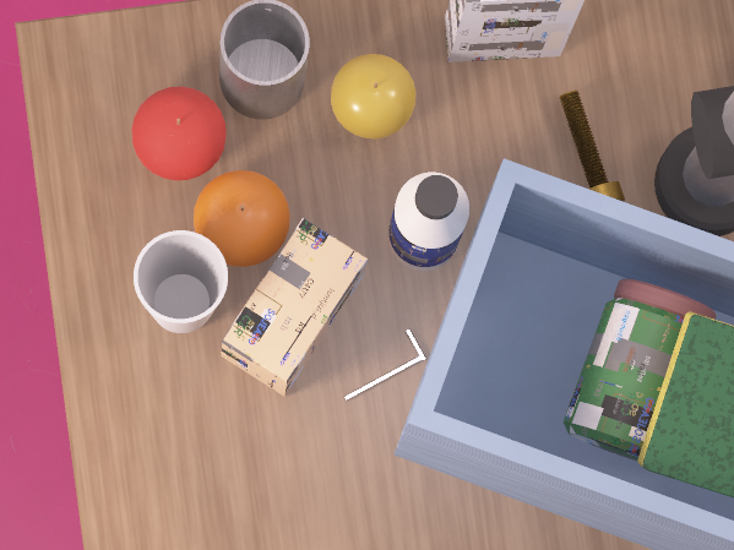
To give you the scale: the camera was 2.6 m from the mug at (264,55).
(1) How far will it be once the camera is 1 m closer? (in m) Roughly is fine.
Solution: 1.6
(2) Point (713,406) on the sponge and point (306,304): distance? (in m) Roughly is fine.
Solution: 0.3
